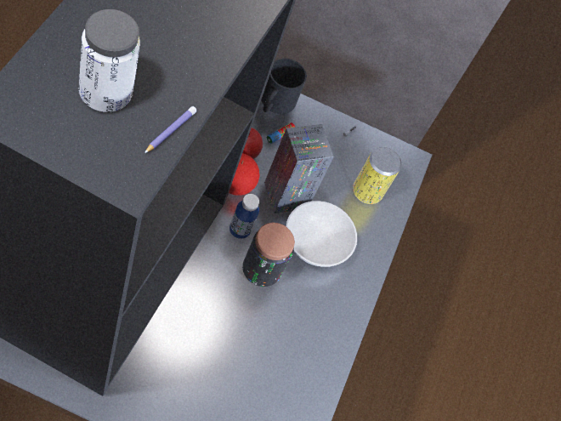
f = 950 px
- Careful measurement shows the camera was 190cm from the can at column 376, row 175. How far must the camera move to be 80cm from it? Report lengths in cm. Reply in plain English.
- It works out to 110cm.
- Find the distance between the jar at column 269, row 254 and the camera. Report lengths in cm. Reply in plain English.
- Depth: 173.6cm.
